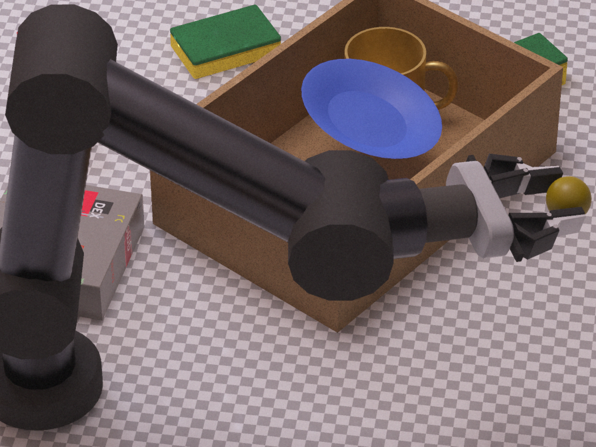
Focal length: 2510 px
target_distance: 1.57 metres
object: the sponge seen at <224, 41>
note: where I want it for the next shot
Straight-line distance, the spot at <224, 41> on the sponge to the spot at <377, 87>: 0.26 metres.
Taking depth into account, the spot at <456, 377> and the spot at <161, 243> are 0.37 metres apart.
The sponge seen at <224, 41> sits 2.91 metres from the camera.
